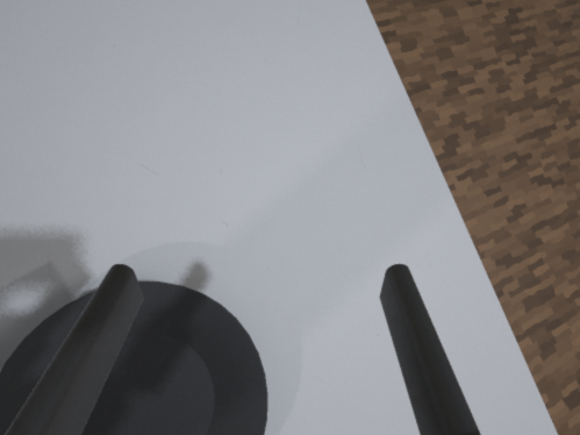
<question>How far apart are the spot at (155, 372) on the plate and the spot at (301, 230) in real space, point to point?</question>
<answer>175 millimeters</answer>
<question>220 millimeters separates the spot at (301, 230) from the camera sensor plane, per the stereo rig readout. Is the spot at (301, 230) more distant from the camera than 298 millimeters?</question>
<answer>no</answer>
